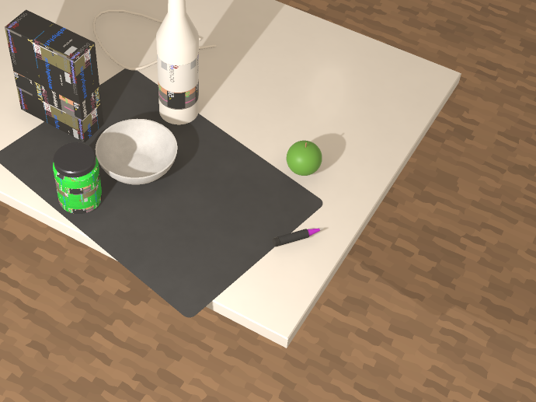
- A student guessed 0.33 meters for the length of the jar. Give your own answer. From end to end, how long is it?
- Roughly 0.13 meters.
